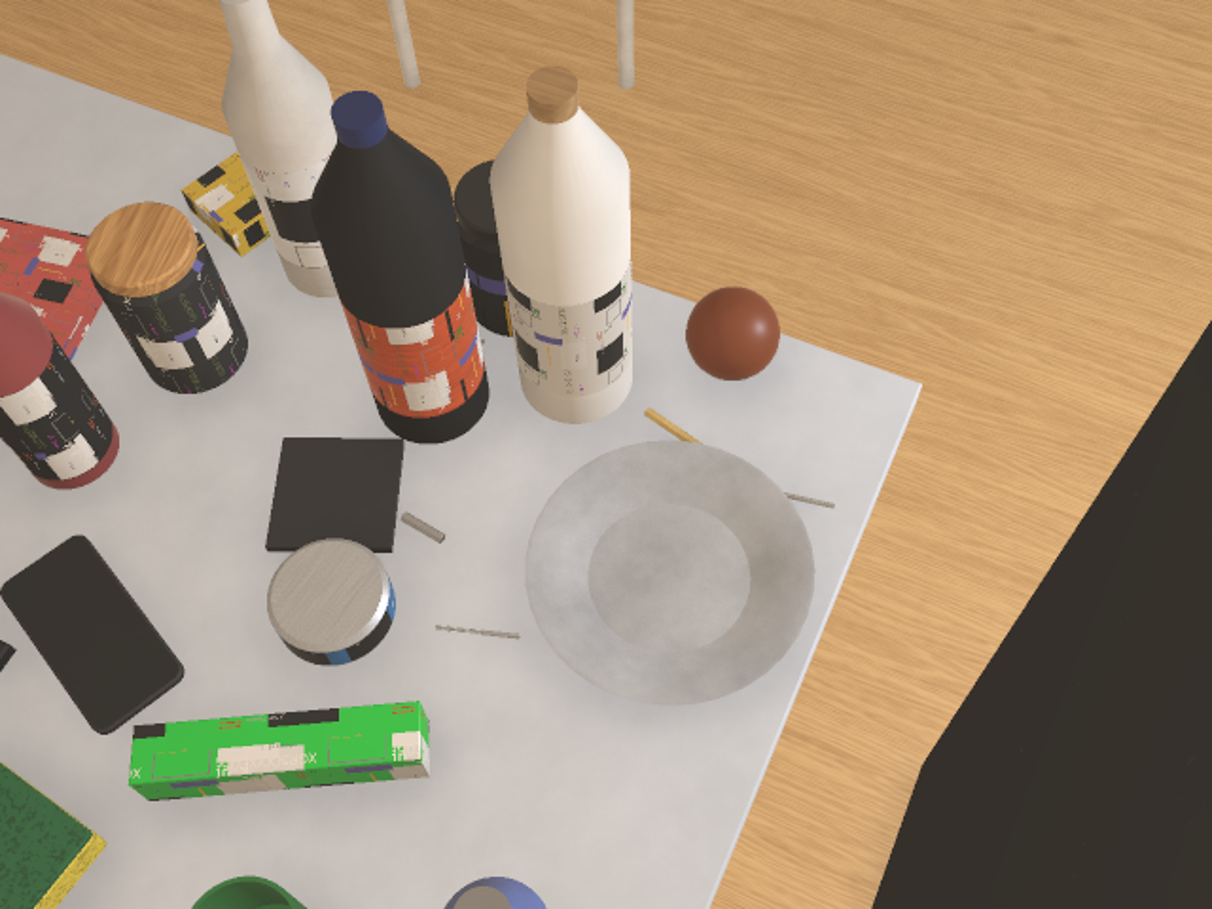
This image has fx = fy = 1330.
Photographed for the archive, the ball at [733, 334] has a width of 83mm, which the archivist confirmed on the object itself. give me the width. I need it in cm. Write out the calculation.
Physical size = 8.3 cm, as given
So the width is 8.3 cm.
